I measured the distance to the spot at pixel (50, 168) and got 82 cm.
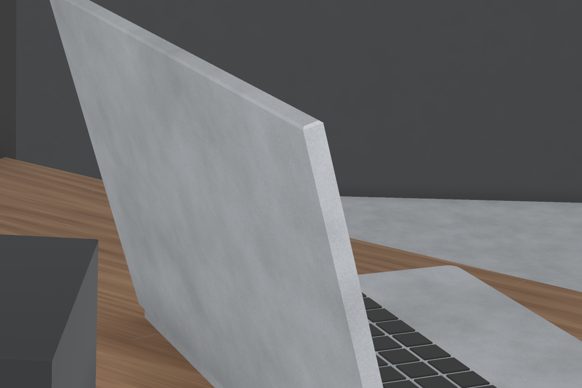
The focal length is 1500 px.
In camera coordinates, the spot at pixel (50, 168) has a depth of 82 cm.
